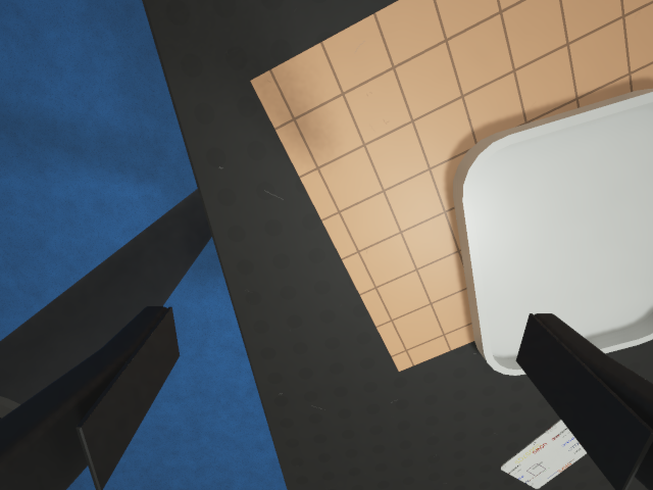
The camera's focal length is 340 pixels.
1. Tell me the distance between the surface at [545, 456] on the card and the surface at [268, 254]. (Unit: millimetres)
about 306 mm
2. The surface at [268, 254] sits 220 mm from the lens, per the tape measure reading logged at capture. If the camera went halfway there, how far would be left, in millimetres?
110 mm
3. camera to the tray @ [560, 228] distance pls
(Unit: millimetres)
about 221 mm
